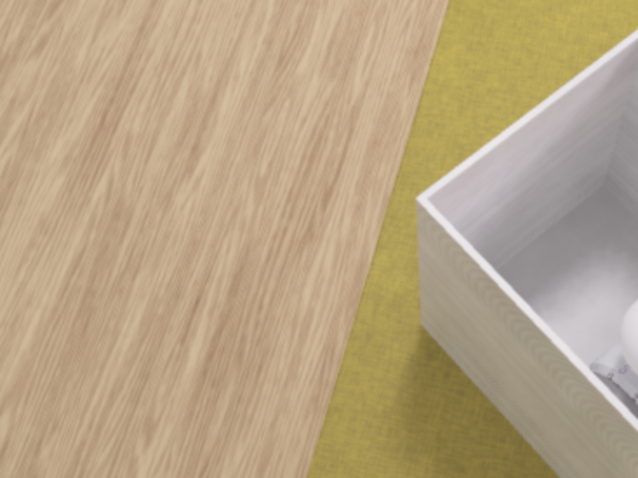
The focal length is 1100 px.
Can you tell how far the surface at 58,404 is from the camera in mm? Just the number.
1813
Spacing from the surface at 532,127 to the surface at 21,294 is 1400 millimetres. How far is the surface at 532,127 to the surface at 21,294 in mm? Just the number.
1400
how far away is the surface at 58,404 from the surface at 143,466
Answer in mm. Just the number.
185
